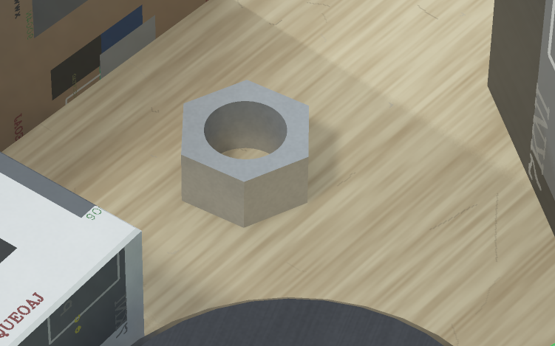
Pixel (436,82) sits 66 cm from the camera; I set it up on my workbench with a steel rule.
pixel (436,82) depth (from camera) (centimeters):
66
